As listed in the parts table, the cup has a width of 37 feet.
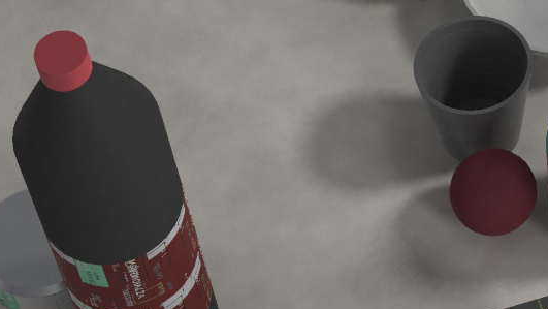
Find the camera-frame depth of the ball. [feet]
5.7 feet
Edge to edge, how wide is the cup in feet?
Roughly 0.2 feet. The 37 feet figure must have the wrong number or unit.
